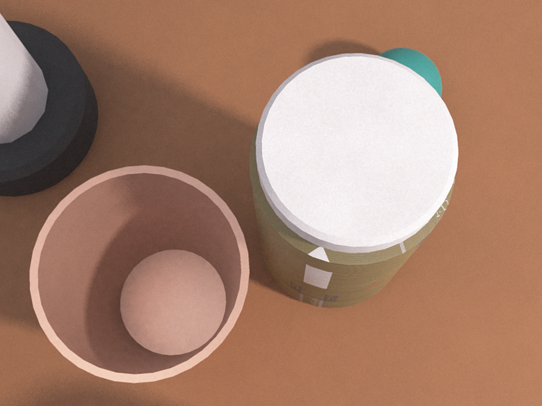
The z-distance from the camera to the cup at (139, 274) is 407 mm.
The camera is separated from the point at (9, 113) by 367 mm.
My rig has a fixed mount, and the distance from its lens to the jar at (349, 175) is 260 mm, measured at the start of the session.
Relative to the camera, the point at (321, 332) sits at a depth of 400 mm.
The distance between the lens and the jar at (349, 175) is 260 mm.
